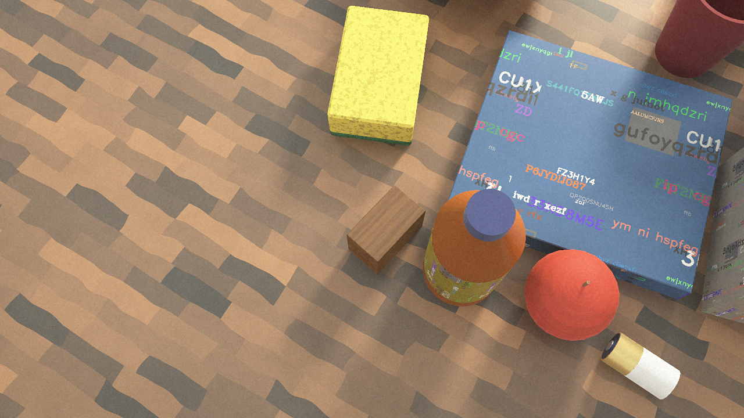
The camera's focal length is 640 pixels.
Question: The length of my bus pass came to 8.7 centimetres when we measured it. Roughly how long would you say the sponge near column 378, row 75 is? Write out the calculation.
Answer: Distance ≈ 55.5 cm
Endpoints: (367, 140), (386, 9)
Size in pixels = √((386 − 367)² + (140 − 9)²) = 132 px
True size = distance × size in pixels ÷ focal length = 55.5 × 132 ÷ 640 = 11.4 cm
